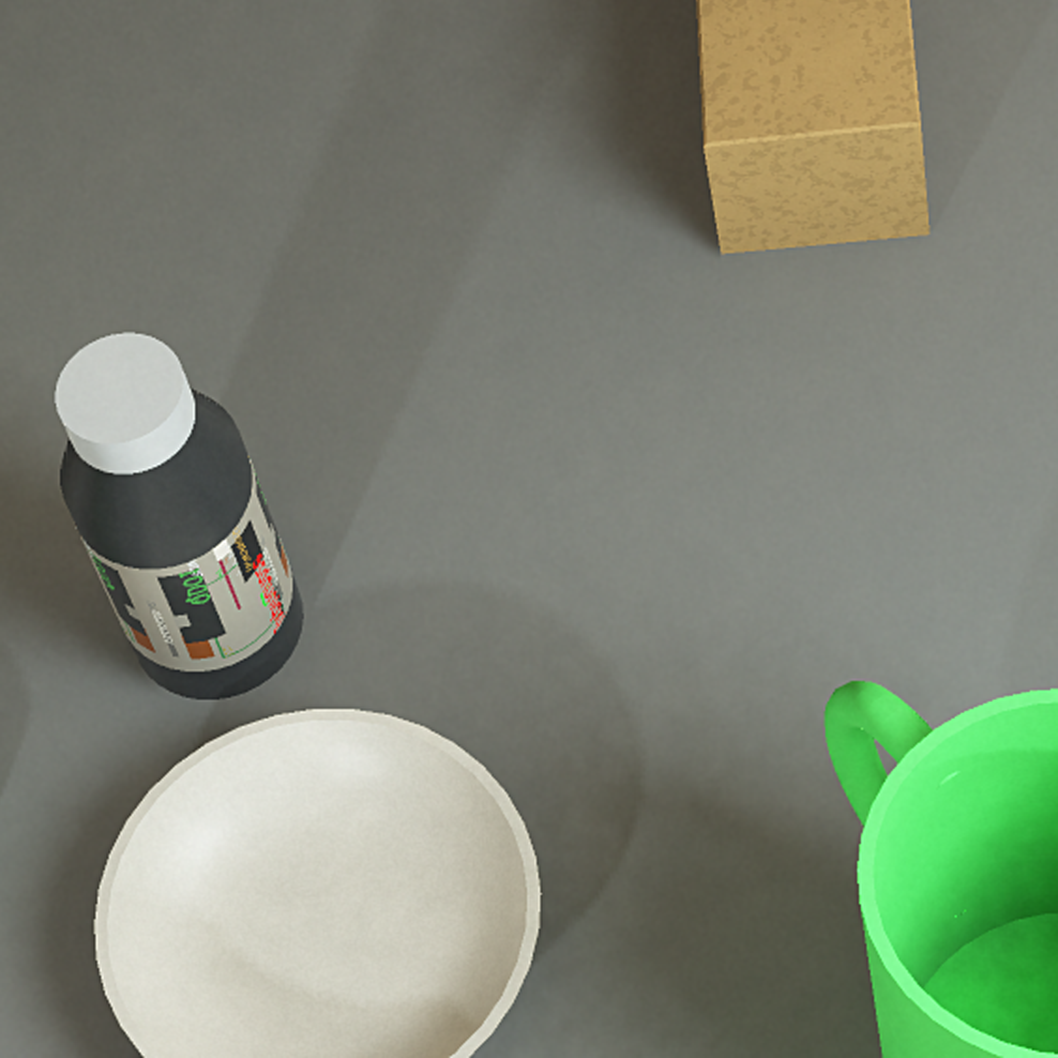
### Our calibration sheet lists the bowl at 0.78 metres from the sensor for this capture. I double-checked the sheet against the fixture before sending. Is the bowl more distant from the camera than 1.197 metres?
nope

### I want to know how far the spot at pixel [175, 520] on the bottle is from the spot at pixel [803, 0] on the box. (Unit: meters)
0.199

